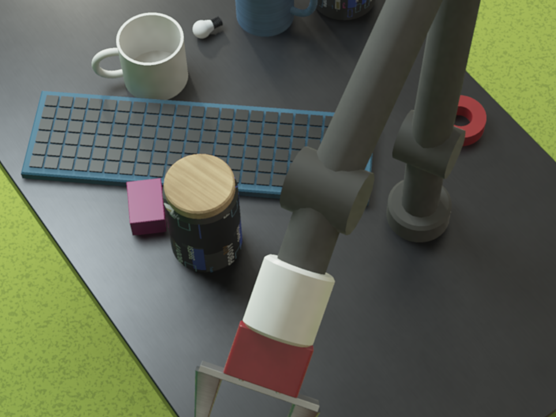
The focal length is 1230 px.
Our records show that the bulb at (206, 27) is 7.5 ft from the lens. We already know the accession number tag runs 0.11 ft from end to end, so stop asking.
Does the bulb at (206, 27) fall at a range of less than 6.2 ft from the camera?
Nope.
